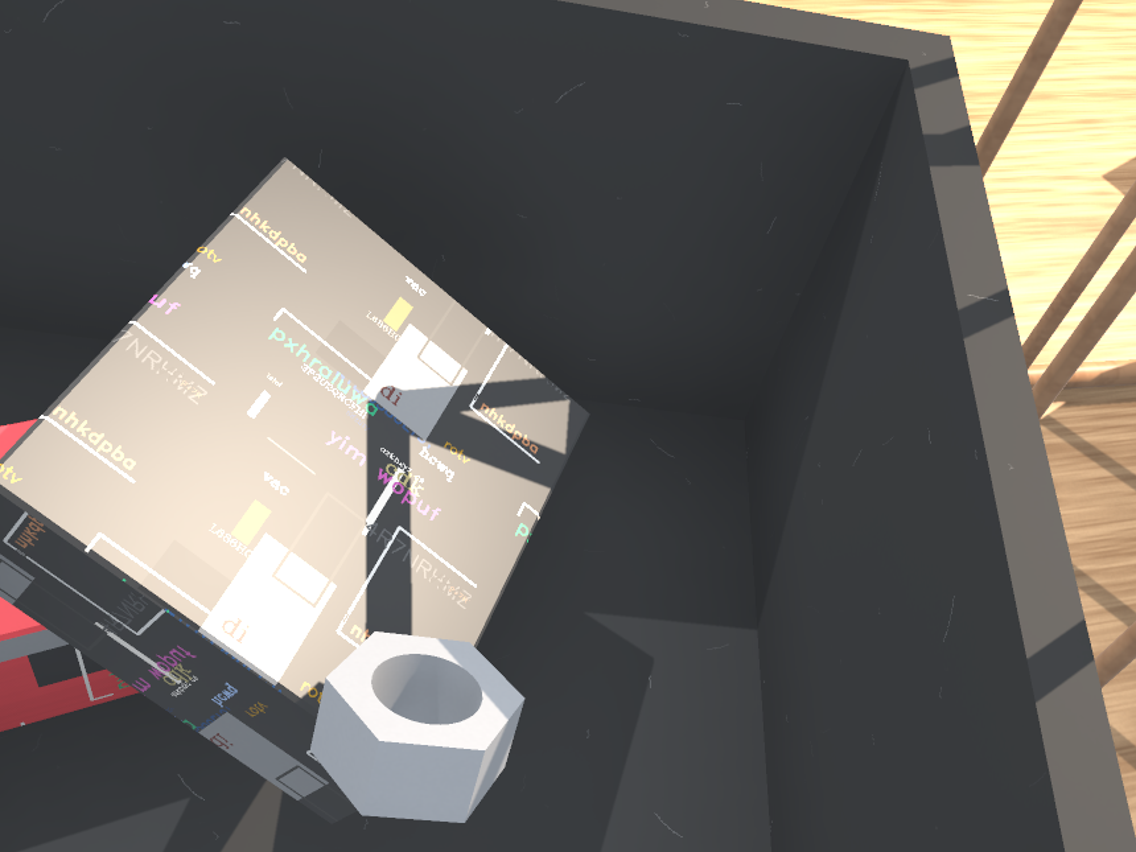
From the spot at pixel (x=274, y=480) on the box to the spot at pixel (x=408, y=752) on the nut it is 57 millimetres.
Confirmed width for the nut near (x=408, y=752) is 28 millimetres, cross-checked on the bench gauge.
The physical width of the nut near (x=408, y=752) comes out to 28 millimetres.
